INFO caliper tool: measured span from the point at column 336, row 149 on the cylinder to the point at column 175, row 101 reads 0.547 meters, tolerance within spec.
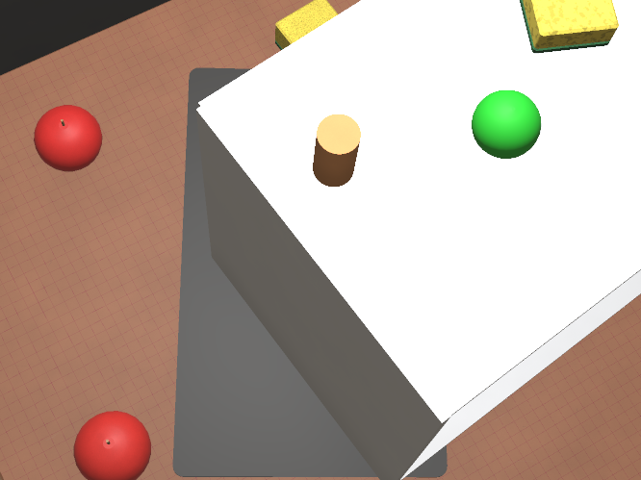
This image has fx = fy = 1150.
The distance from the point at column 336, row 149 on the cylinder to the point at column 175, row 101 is 0.547 meters.
